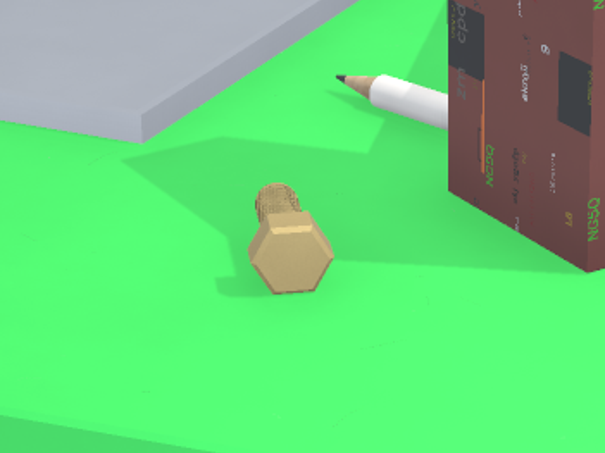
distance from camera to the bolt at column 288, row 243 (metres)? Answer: 0.773 metres.
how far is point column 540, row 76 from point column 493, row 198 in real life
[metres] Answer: 0.062 metres.
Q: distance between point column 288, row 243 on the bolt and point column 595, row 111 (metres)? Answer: 0.113 metres.
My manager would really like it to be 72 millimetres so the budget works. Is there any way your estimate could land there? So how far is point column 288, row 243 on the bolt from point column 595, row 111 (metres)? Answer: 0.113 metres.
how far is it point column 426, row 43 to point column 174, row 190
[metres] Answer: 0.191 metres.
